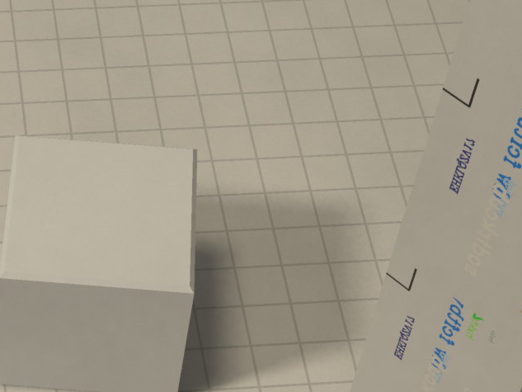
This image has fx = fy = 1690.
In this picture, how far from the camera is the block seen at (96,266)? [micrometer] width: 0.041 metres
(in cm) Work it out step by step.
Real size = 4.1 cm (your figure)
Edge pixels: (1, 259), (194, 274)
Apparent size = sqrt((194 - 1)**2 + (274 - 259)**2) = 194 px
Distance from the camera = focal length * real size / apparent size = 1690 * 4.1 / 194 = 35.7 cm
